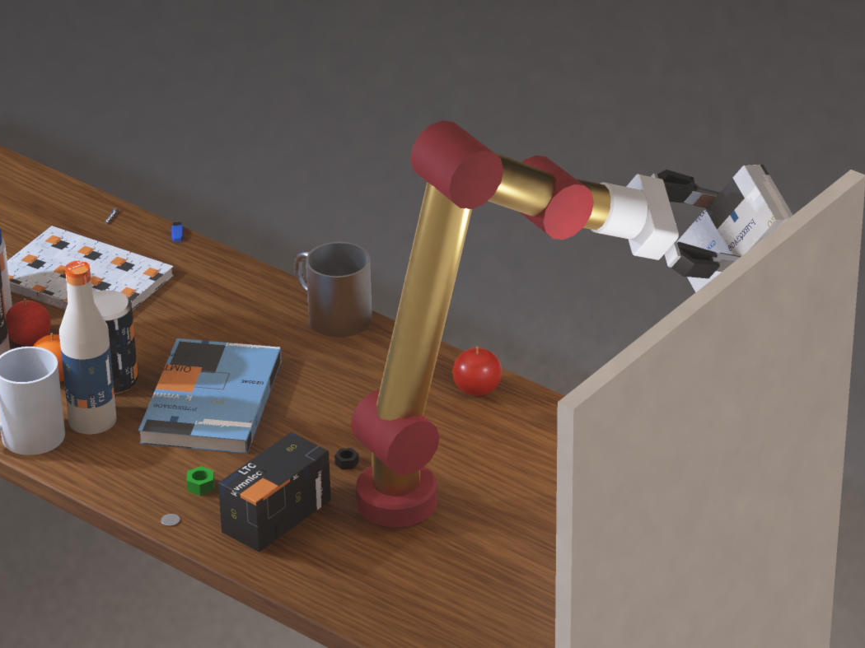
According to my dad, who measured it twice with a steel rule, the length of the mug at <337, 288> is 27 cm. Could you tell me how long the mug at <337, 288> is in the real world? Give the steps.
Real size ≈ 27.0 cm (as stated)
There's nothing to calculate: the length is 27.0 cm.
